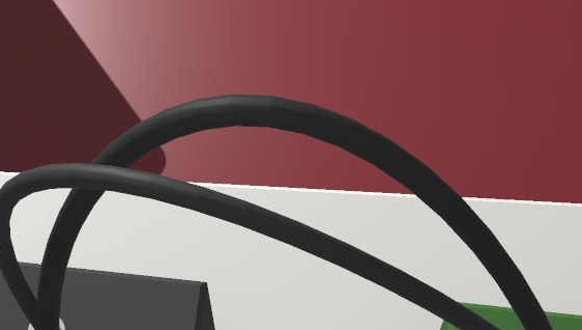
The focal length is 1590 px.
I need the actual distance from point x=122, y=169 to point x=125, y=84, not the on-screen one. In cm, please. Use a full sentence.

Taking depth into account, point x=122, y=169 and point x=125, y=84 are 111 cm apart.

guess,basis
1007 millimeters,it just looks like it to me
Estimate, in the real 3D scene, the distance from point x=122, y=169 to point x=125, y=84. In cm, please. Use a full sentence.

Measured point to point, point x=122, y=169 and point x=125, y=84 are 111 cm apart.

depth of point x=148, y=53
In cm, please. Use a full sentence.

Along the camera's viewing axis, point x=148, y=53 is 148 cm out.

